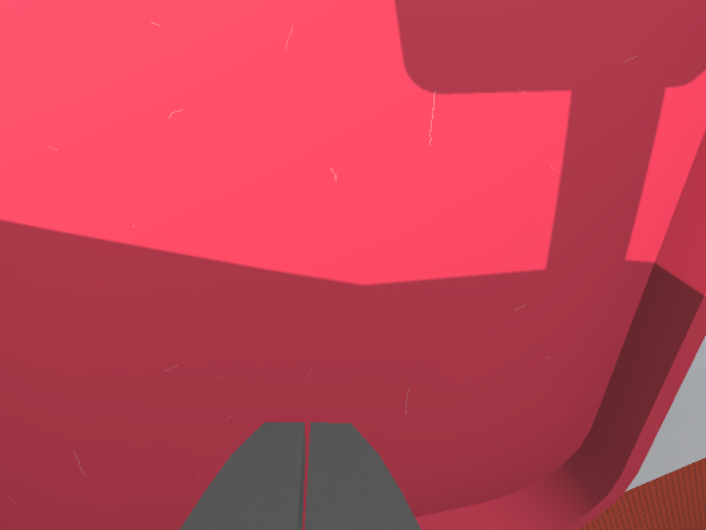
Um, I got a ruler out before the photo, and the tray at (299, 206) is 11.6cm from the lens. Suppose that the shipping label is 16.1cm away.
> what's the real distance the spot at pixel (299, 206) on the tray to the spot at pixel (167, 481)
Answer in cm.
8.3
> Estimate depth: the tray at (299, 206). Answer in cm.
11.6
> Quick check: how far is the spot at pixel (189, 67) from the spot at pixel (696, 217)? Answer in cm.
10.2
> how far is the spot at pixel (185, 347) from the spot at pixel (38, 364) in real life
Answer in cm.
2.8
